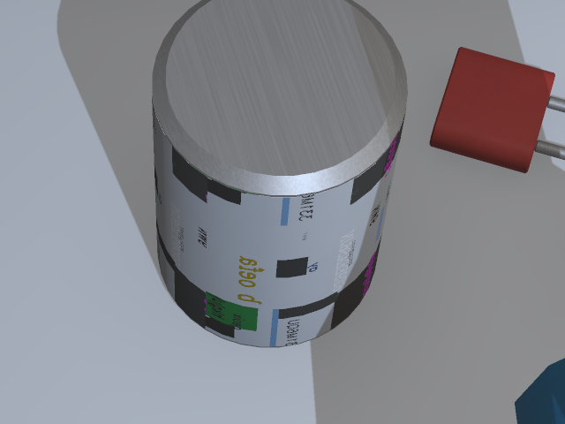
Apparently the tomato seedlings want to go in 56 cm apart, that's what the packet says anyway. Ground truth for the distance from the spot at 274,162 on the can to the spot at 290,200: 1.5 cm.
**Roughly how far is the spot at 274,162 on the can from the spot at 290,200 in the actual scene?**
1.5 cm

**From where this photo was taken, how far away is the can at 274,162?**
66.9 cm

